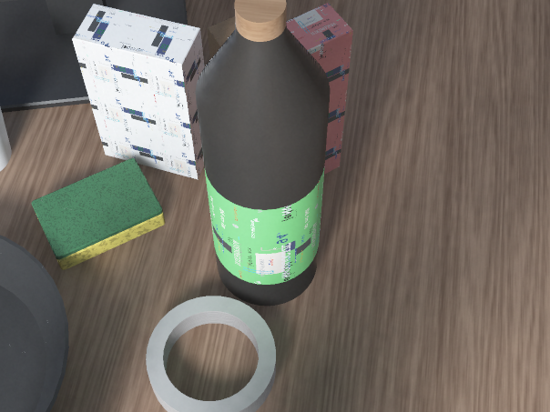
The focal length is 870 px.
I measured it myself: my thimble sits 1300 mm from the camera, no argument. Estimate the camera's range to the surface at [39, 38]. Roughly 890 mm.
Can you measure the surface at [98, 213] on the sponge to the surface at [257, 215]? Roughly 202 mm.
